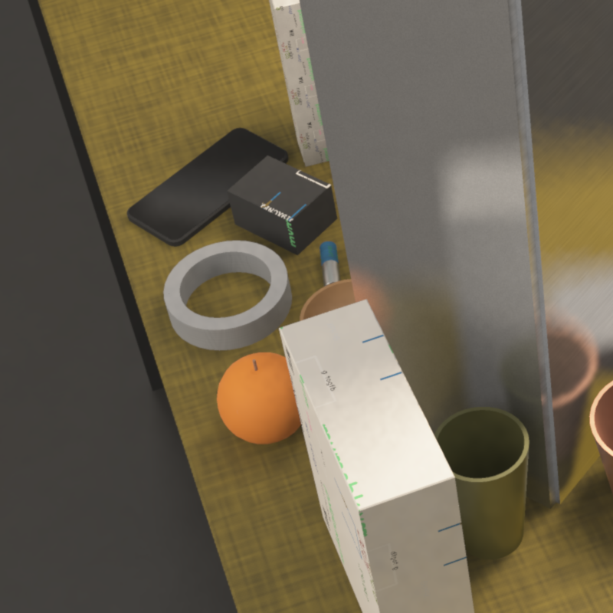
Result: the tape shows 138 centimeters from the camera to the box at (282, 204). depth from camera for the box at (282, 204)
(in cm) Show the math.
Depth = 138.0 cm, as given
No estimate is needed, so the answer is 138.0 cm.
